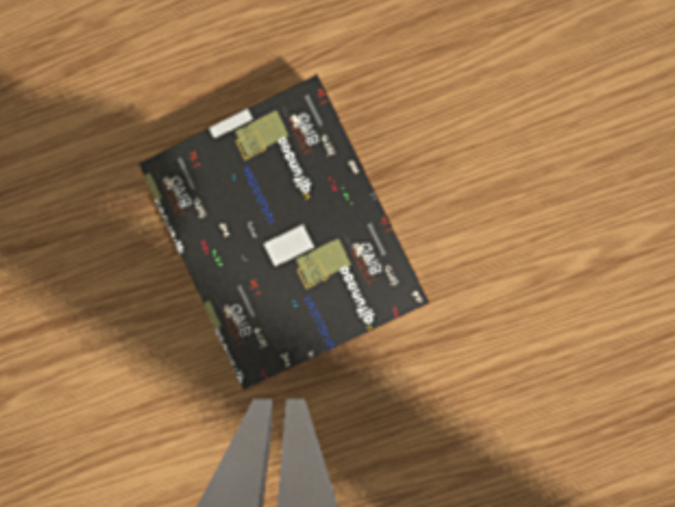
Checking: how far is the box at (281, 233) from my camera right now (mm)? 280
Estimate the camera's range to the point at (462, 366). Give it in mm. 317
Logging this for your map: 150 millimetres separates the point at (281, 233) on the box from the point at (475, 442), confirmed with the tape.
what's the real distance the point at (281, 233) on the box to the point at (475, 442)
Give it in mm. 150
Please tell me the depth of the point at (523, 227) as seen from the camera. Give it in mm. 306
